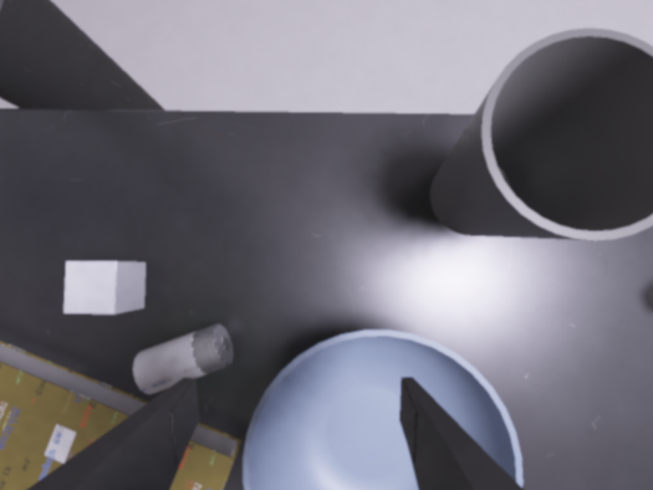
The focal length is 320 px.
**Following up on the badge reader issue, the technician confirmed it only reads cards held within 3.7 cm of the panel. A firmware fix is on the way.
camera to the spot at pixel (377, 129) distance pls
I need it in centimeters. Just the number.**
21.5

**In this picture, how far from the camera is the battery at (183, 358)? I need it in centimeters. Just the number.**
18.1

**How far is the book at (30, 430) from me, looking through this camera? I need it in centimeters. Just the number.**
18.4

